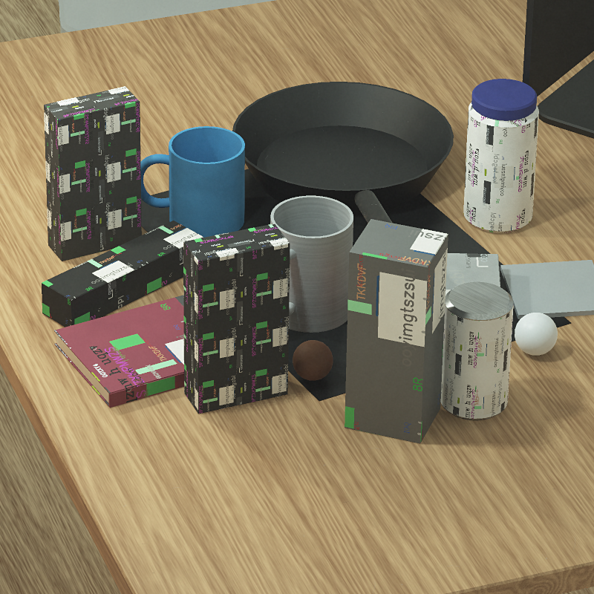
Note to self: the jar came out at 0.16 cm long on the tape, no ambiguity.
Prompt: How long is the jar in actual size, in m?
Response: I think there's been a mix-up: it looks like 0.16 metres, not 0.16 cm.

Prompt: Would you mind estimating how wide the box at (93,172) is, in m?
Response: about 0.1 metres

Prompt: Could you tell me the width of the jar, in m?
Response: about 0.07 metres

